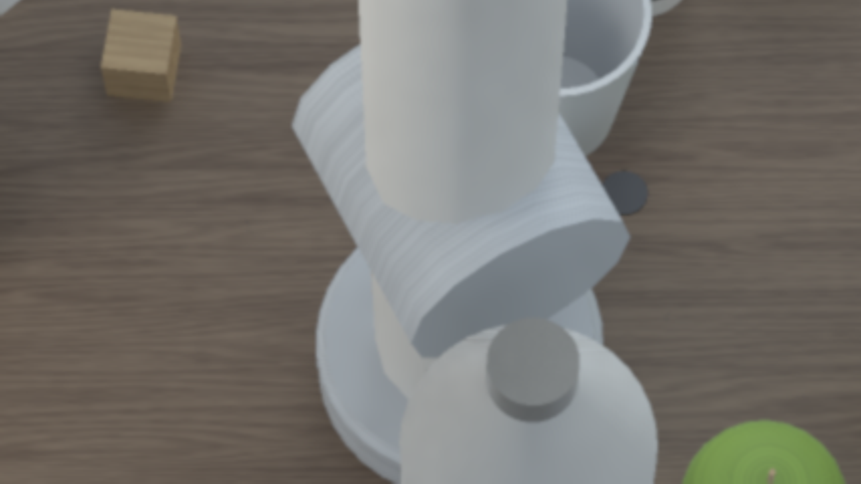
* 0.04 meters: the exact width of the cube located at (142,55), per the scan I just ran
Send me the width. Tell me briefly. 0.04 meters, going by the figure you gave.
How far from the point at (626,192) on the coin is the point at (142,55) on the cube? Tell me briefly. Straight line: 0.27 meters.
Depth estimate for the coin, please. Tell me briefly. 1.82 meters from the camera.
